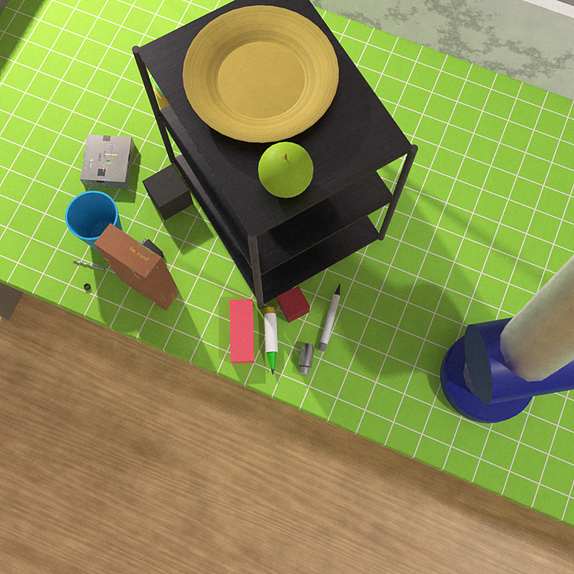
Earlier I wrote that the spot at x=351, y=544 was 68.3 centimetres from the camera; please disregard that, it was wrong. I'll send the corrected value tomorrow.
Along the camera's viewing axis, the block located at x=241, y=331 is 112.8 centimetres out.
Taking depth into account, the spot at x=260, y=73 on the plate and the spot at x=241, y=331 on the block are 40.2 centimetres apart.
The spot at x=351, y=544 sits 167 centimetres from the camera.
